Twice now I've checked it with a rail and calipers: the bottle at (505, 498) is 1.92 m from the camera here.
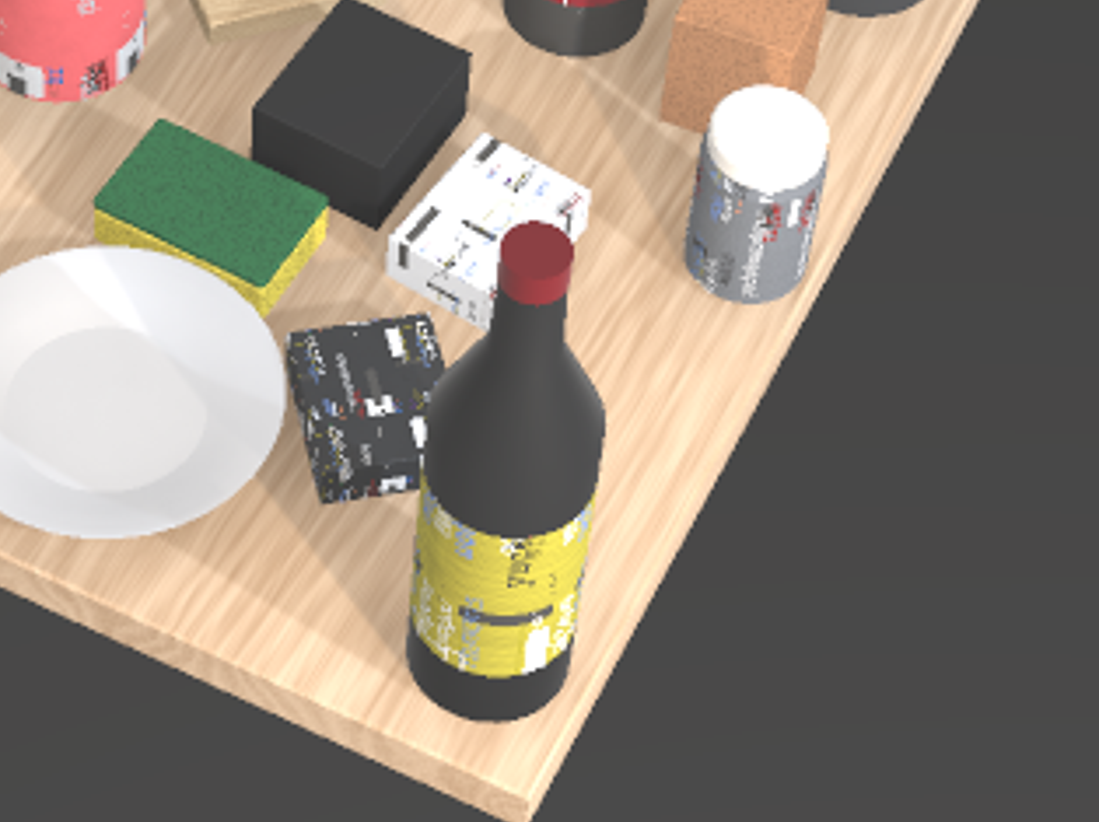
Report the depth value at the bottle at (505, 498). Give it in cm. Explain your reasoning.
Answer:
Distance from the camera ≈ 192.0 cm, as given
There's nothing to calculate: the depth is 192.0 cm.
